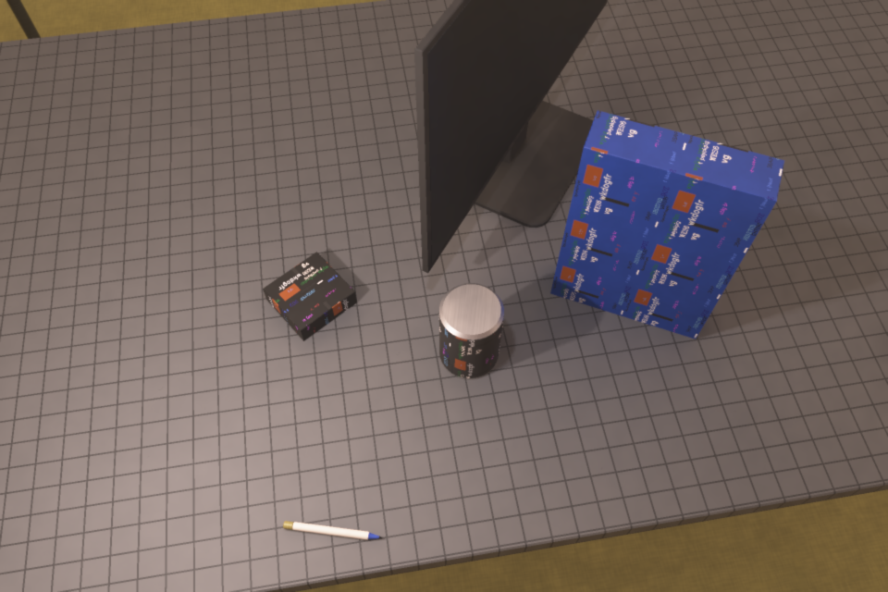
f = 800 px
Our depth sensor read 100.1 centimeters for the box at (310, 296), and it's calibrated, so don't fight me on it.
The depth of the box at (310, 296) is 100.1 centimeters.
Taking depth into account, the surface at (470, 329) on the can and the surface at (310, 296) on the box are 23.2 centimeters apart.
